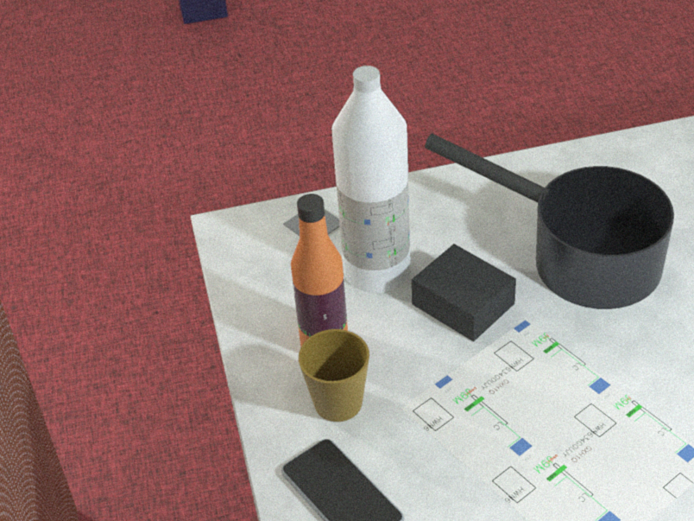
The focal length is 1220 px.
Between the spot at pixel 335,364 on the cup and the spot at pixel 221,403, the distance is 0.84 metres.
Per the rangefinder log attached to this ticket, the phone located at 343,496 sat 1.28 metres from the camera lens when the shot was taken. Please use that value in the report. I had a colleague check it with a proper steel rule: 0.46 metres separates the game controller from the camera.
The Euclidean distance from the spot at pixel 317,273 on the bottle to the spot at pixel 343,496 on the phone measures 0.24 metres.
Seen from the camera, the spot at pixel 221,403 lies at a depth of 2.14 metres.
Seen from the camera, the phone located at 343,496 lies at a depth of 1.28 metres.
